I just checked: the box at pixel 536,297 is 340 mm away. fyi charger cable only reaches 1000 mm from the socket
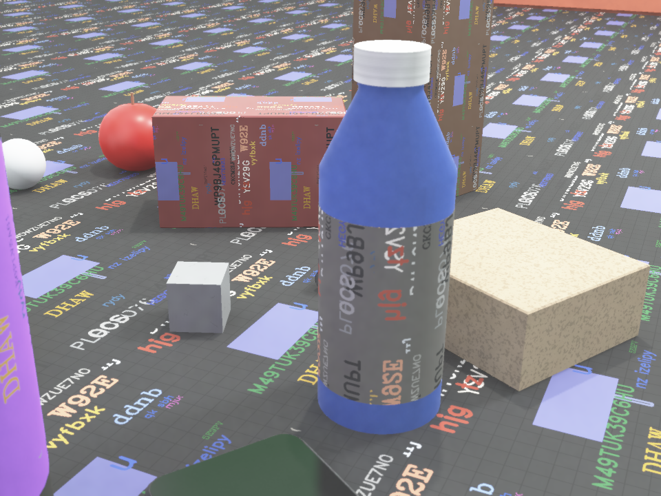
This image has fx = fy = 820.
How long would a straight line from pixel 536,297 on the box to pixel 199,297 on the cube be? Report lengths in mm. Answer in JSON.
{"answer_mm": 152}

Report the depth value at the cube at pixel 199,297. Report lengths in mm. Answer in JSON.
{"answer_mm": 379}

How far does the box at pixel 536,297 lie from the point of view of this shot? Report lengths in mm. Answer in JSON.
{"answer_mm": 340}

